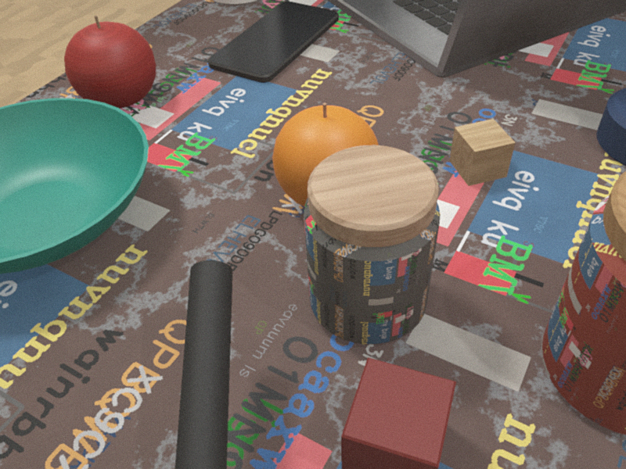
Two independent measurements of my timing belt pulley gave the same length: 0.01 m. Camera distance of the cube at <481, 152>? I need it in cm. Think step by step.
Actual size ≈ 5.0 cm
Edges: (450, 159), (514, 145)
Size in pixels = sqrt((514 - 450)^2 + (159 - 145)^2) = 66 px
Focal length ≈ 590 px
Depth = focal length * actual size / size in pixels = 590 * 5.0 / 66 = 44.7 cm
